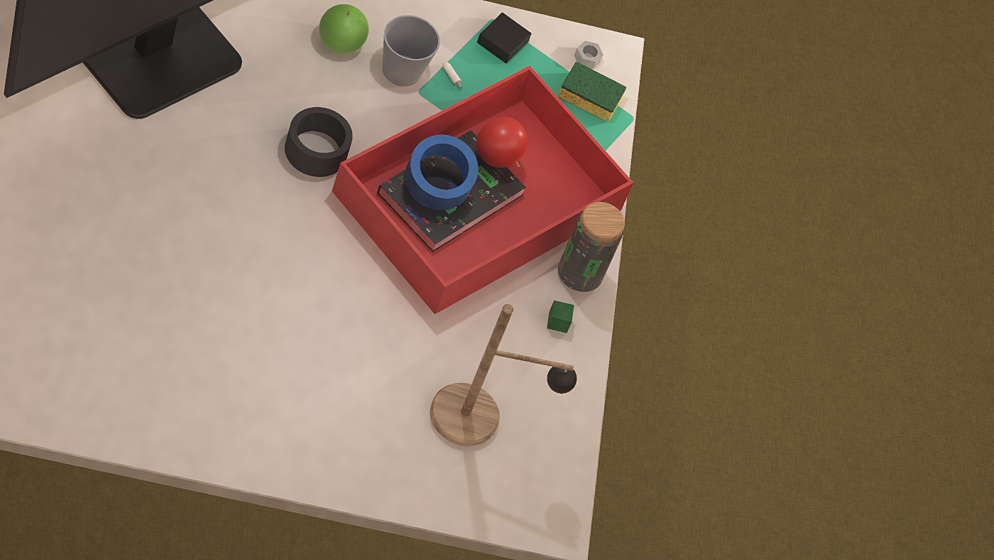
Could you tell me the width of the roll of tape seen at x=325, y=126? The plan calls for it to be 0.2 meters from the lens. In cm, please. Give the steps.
Distance from the camera ≈ 443.7 cm
Edge pixels: (288, 133), (348, 150)
Size in the image = √((348 − 288)² + (150 − 133)²) = 62 px
Focal length ≈ 2910 px
True size = distance from the camera × size in the image ÷ focal length = 443.7 × 62 ÷ 2910 = 9.5 cm
